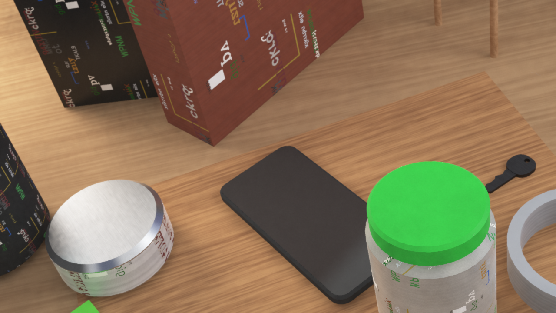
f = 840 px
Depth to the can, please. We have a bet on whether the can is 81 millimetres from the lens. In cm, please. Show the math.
True size ≈ 8.2 cm
Opposite edges: (55, 265), (165, 210)
Size in the image = sqrt((165 - 55)^2 + (265 - 210)^2) = 123 px
Distance = focal length * true size / size in the image = 840 * 8.2 / 123 = 56.0 cm
